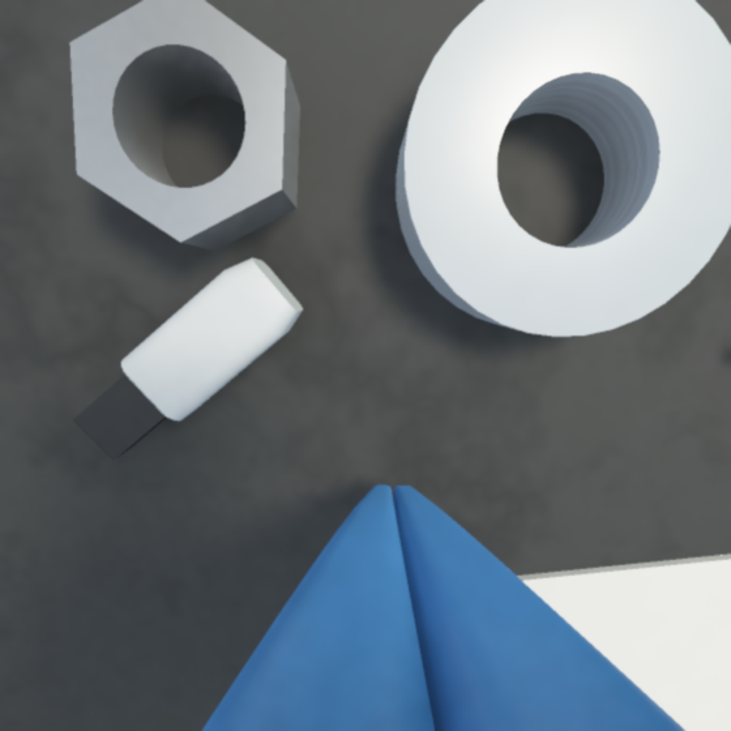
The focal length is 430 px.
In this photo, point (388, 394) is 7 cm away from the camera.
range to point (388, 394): 7 cm
